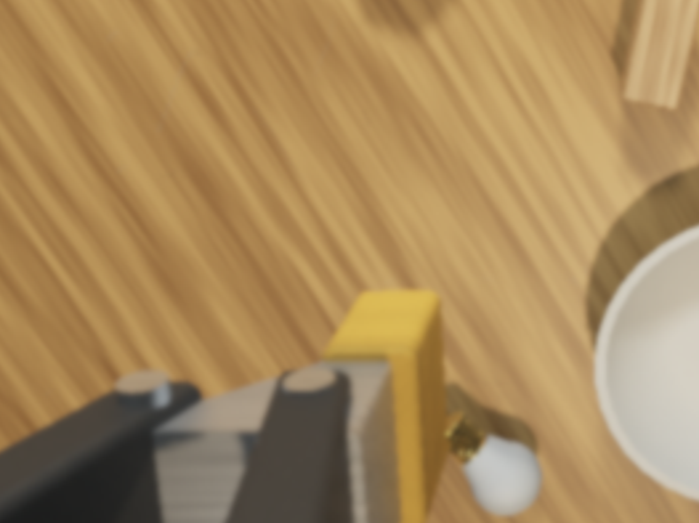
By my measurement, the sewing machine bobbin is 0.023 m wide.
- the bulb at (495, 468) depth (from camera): 0.365 m
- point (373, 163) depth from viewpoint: 0.357 m
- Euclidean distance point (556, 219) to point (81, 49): 0.145 m
